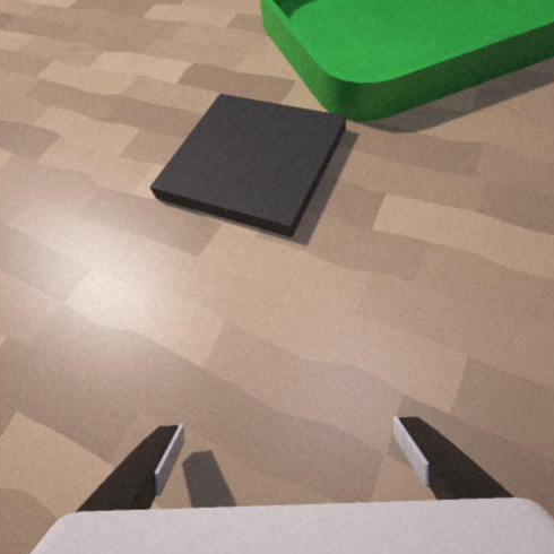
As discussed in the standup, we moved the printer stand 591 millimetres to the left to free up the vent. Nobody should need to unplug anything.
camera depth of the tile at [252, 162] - 177 millimetres.
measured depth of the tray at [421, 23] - 227 millimetres.
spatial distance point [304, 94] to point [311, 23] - 66 millimetres.
